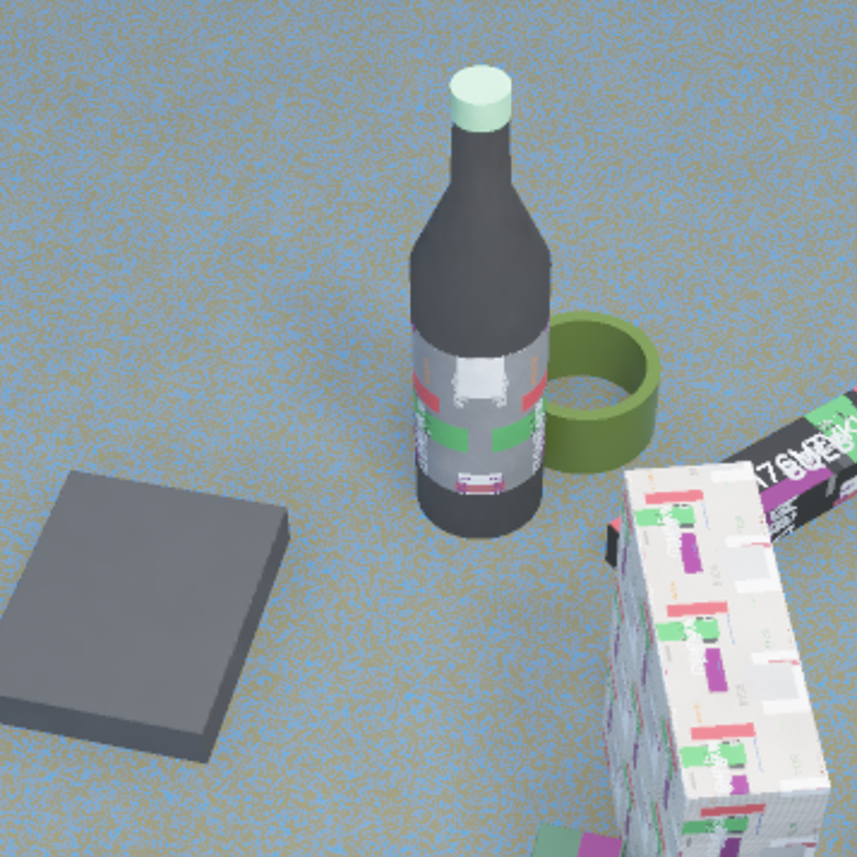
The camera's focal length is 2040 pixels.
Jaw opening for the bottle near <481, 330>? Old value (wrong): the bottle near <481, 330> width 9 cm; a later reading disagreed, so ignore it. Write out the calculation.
Distance from the camera: about 108.2 cm
Edges: (411, 303), (548, 303)
Apparent size = 548 - 411 = 137 px
Physical size = distance from the camera * apparent size / focal length = 108.2 * 137 / 2040 = 7.3 cm
